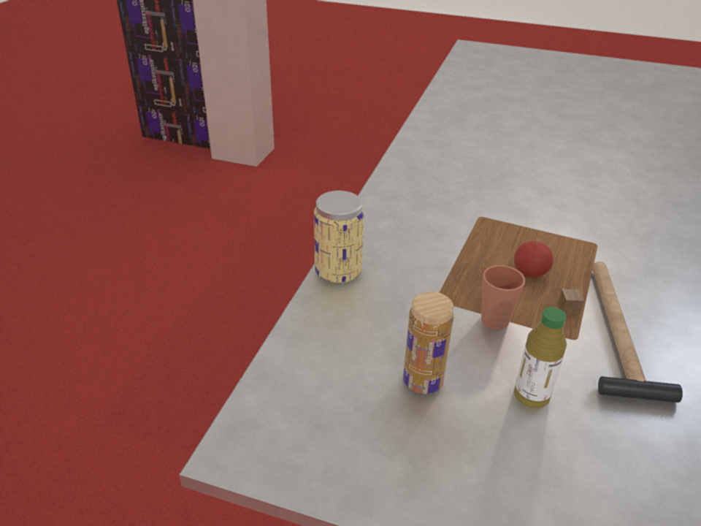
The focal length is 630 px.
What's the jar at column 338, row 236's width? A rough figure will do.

~0.08 meters

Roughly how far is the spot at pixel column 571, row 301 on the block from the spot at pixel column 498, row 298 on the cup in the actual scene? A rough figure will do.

~0.15 meters

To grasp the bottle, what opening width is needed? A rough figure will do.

~0.05 meters

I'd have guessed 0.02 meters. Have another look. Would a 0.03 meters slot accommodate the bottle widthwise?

no

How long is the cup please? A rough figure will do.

~0.1 meters

